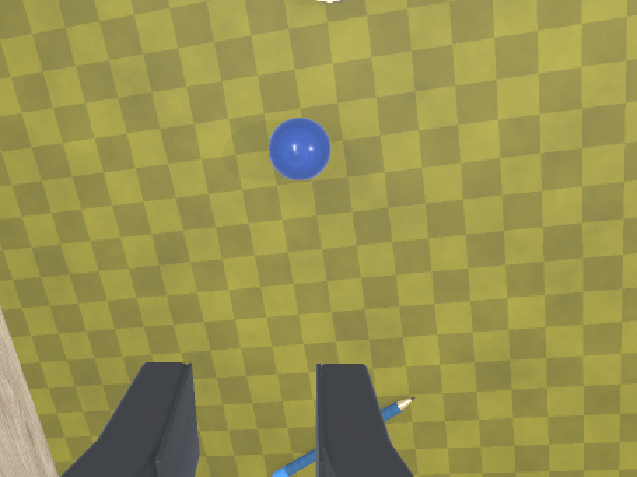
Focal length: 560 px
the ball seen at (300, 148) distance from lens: 0.36 m
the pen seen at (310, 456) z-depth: 0.479 m
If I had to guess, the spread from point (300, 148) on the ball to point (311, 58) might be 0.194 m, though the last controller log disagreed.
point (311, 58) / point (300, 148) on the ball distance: 0.07 m
